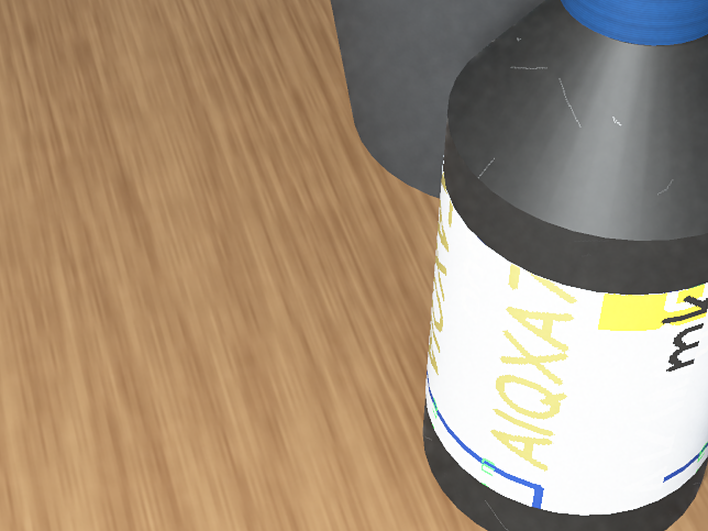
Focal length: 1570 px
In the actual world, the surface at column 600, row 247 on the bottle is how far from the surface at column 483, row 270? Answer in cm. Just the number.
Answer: 2.8
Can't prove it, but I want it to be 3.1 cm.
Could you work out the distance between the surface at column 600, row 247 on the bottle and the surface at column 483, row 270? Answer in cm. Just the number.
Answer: 2.8
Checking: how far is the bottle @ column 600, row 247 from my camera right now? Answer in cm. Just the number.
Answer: 27.5
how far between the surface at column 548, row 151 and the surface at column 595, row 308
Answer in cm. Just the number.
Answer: 3.1
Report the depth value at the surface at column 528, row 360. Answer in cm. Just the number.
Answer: 30.1
